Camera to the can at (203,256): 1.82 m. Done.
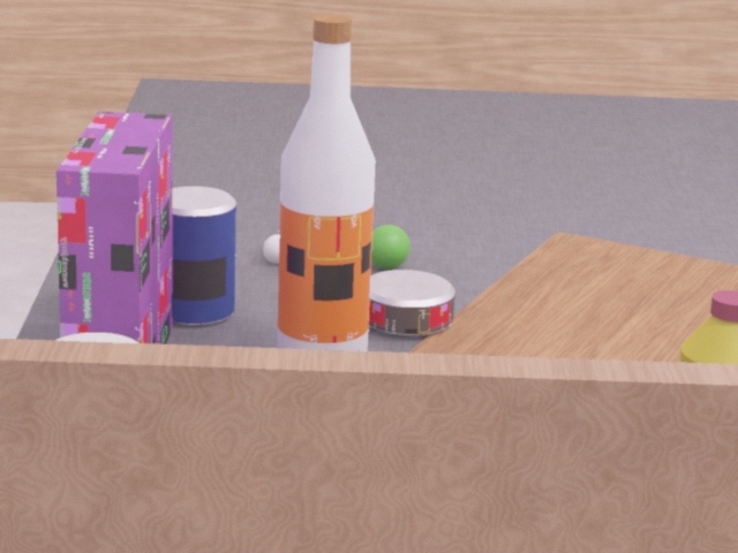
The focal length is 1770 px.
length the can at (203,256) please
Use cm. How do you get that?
Depth = 182.0 cm (as stated)
Edges: (204, 187), (204, 326)
Span in pixels = 326 - 187 = 139 px
Physical span = depth * span in pixels / focal length = 182.0 * 139 / 1770 = 14.3 cm
